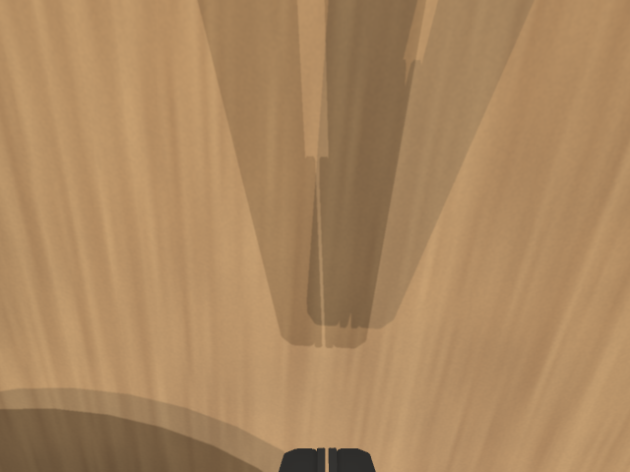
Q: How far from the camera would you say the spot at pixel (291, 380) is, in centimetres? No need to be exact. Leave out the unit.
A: 11
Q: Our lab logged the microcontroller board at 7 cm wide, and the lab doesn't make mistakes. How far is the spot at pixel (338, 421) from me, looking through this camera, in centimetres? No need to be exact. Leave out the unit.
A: 11
